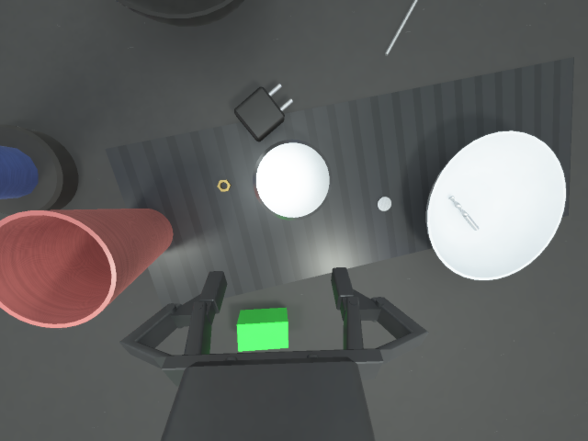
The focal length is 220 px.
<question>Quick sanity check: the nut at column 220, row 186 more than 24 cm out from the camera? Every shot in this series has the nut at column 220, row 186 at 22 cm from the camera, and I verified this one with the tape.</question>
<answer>no</answer>
